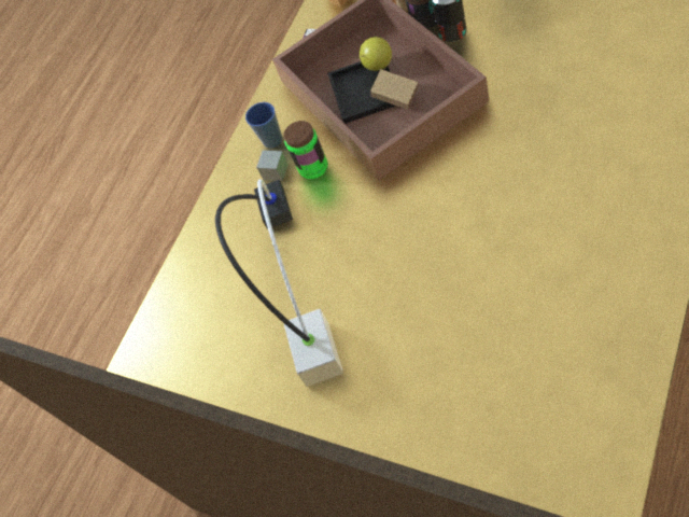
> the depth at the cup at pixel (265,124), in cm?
Approx. 179 centimetres.
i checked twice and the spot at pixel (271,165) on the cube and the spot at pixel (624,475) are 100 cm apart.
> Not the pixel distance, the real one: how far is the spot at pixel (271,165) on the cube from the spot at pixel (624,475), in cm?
100 centimetres.
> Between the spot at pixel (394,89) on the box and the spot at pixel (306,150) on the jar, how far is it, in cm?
Approx. 27 centimetres.
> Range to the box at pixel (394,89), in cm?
Approx. 195 centimetres.
